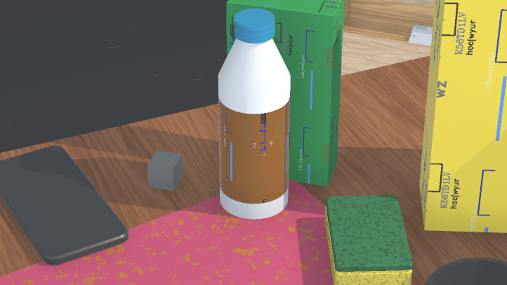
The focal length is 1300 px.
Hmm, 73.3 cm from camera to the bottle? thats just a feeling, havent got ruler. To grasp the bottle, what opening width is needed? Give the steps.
Depth ≈ 98.6 cm
Edge pixels: (218, 113), (289, 113)
Size in pixels = 289 - 218 = 71 px
True size = depth × size in pixels / focal length = 98.6 × 71 / 1300 = 5.4 cm
